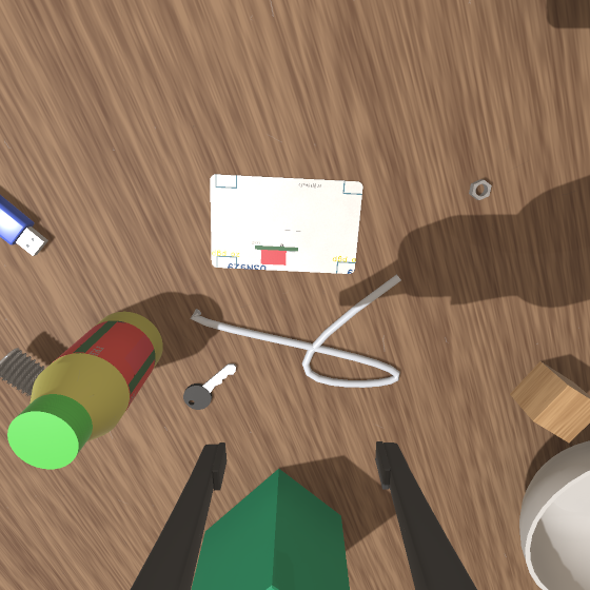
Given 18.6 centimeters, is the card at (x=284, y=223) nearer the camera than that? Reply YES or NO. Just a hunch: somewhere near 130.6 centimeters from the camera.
NO
